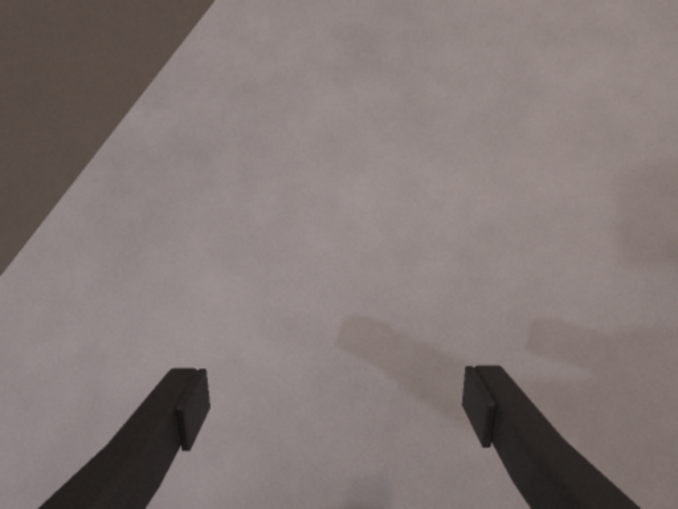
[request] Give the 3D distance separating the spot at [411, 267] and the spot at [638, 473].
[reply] 4.8 in
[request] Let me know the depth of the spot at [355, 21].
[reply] 9.3 in
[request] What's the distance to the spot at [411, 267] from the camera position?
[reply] 7.5 in
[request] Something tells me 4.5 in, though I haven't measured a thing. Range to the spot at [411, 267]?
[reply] 7.5 in
